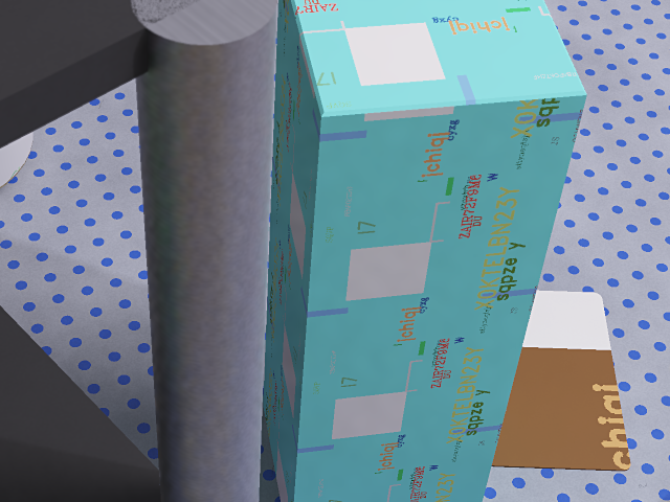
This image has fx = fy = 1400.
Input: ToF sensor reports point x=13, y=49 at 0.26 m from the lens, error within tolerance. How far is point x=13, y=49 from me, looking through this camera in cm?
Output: Relative to the camera, point x=13, y=49 sits at a depth of 26 cm.
